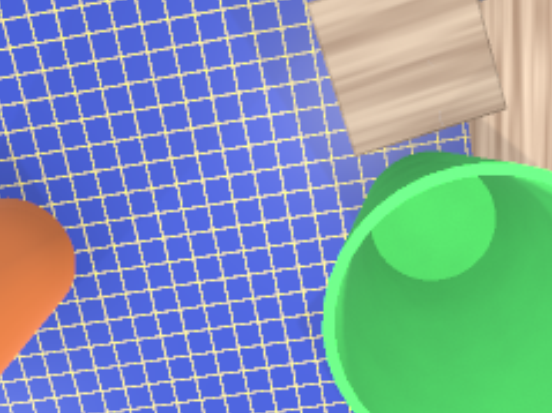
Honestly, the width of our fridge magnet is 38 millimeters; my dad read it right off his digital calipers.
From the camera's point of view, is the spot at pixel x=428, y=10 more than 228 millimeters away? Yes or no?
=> No
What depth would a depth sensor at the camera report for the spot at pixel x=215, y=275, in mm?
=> 269 millimeters
